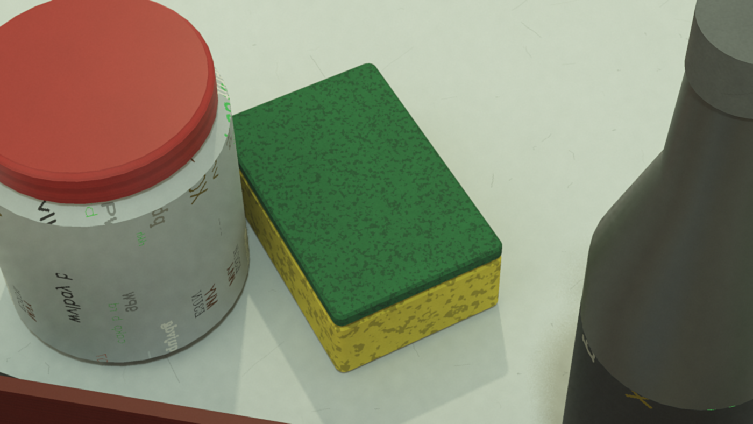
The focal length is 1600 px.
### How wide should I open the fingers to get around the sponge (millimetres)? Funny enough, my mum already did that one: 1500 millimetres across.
That 1500 millimetres doesn't fit this picture. I'd estimate 72 millimetres.

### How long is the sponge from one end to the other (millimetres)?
106 millimetres

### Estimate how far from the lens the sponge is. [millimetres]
562 millimetres

